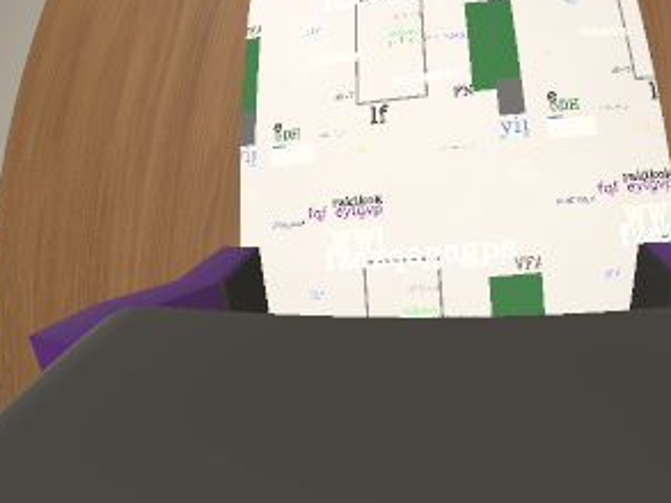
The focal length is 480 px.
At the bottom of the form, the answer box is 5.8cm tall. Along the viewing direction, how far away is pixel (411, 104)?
approximately 21.8cm

